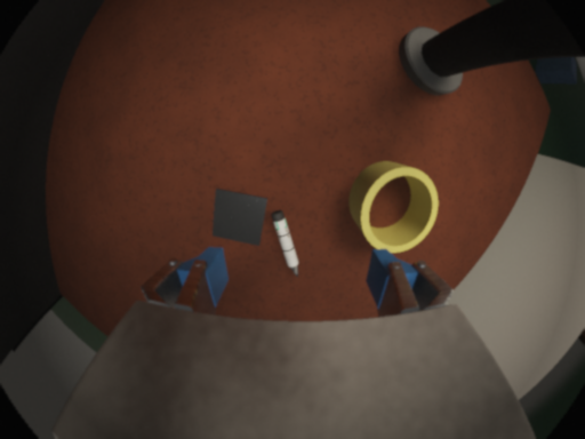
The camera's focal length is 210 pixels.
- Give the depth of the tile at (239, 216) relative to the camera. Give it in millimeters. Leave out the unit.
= 240
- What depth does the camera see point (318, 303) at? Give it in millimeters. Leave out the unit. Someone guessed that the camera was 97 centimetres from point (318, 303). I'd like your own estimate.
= 294
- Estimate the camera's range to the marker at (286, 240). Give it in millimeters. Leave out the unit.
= 239
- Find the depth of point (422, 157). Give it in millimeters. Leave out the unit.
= 213
